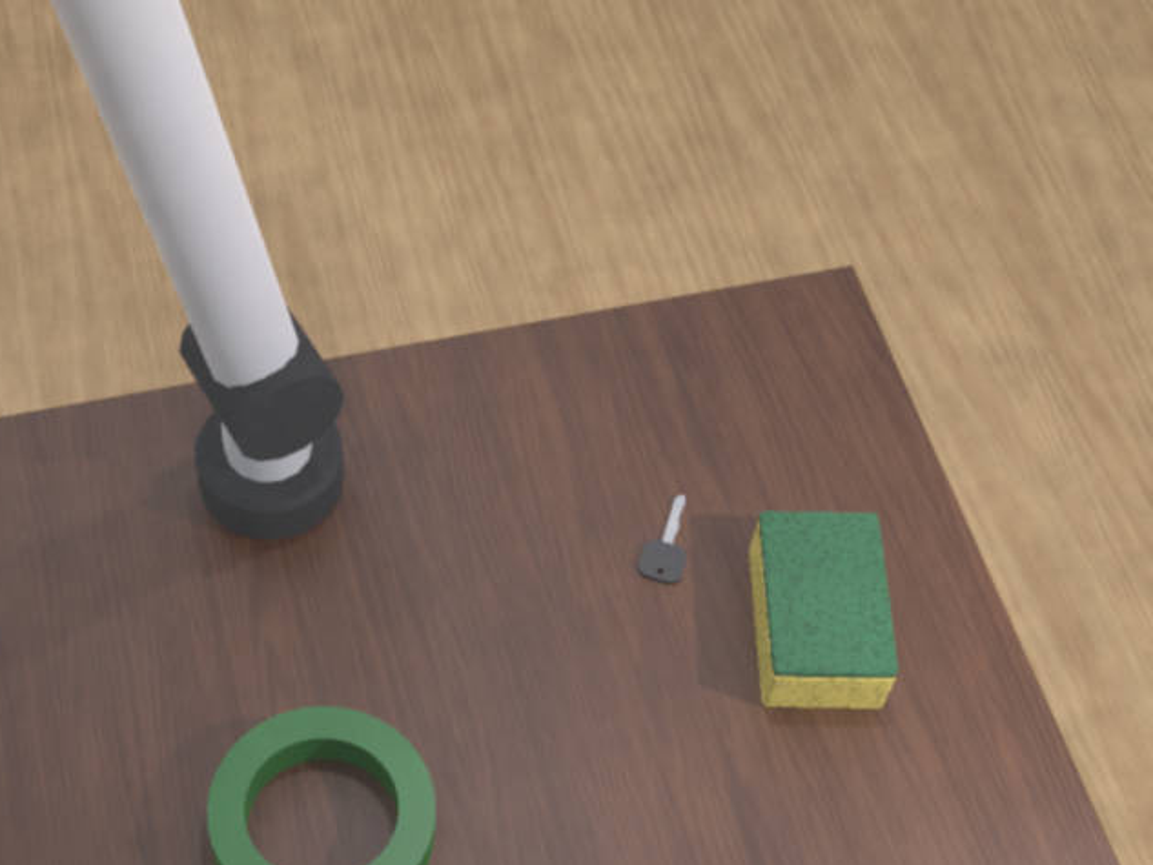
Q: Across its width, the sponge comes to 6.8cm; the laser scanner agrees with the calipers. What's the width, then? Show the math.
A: Actual size = 6.8 cm, as given
There's nothing to calculate: the width is 6.8 cm.
